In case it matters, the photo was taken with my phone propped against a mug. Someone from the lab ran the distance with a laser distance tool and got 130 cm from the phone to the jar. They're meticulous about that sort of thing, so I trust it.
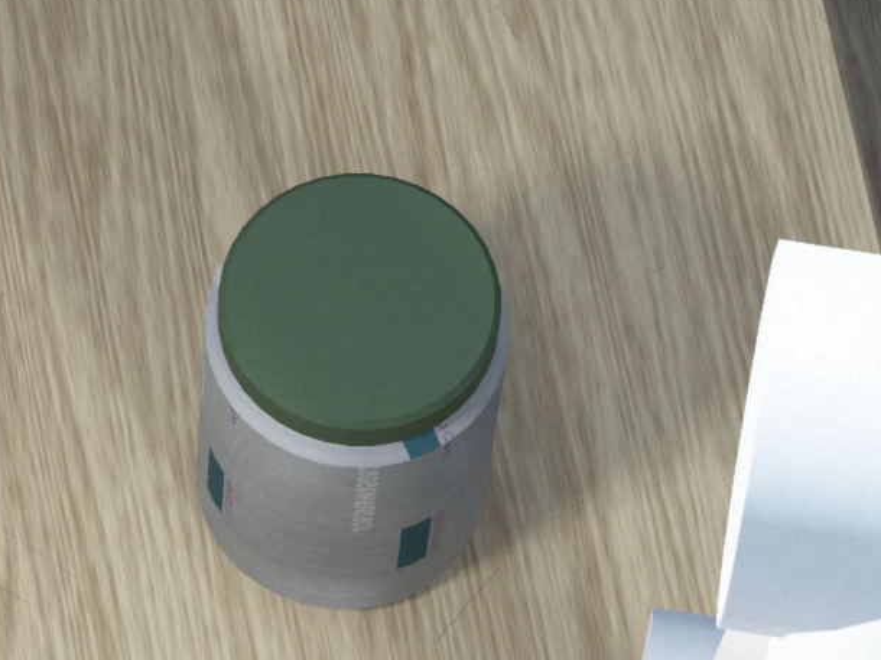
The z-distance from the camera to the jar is 130 cm.
